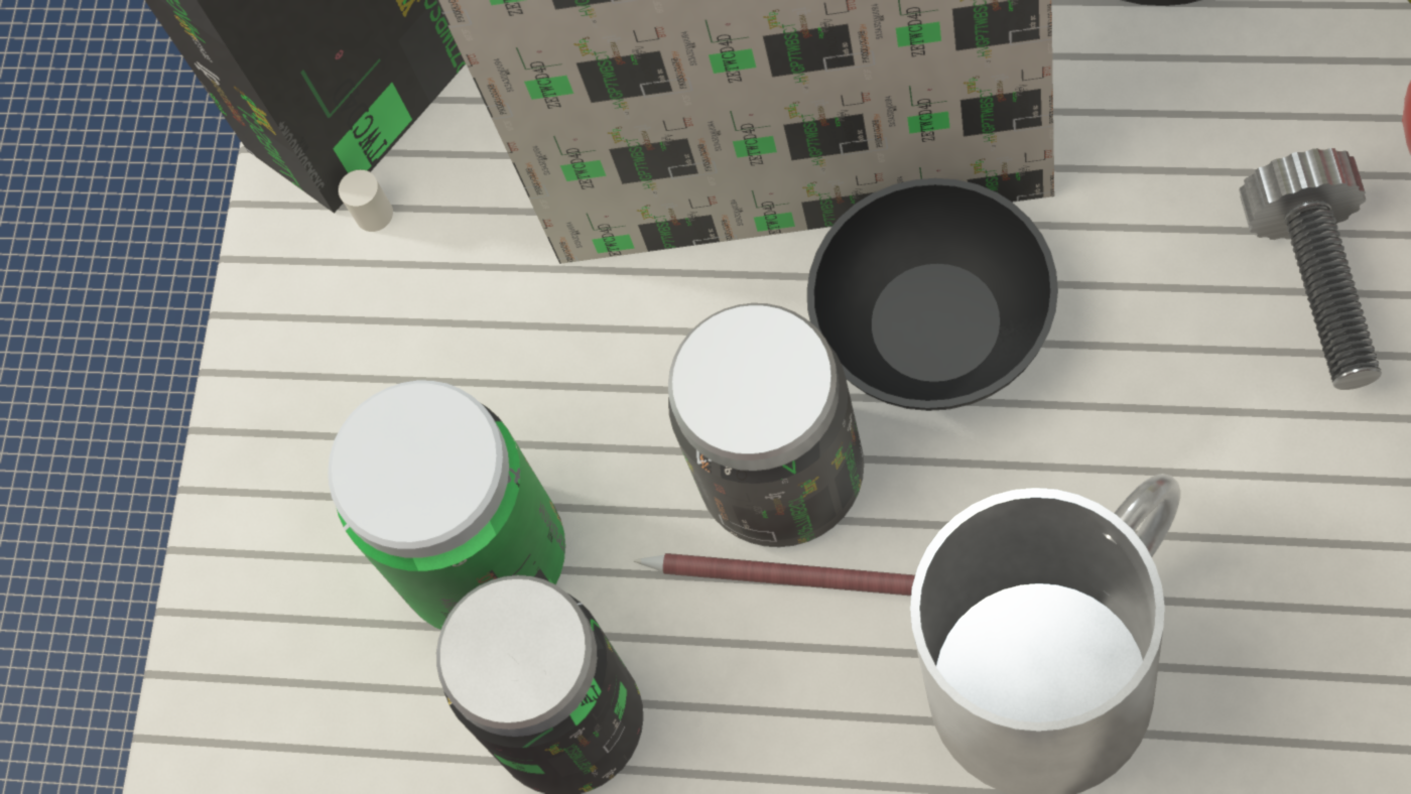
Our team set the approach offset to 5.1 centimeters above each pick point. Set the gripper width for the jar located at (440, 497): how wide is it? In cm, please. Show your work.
Distance ≈ 91.5 cm
Edges: (362, 551), (522, 454)
Apparent span = sqrt((522 - 362)^2 + (551 - 454)^2) = 187 px
Focal length ≈ 2440 px
Physical span = distance * apparent span / focal length = 91.5 * 187 / 2440 = 7.0 cm
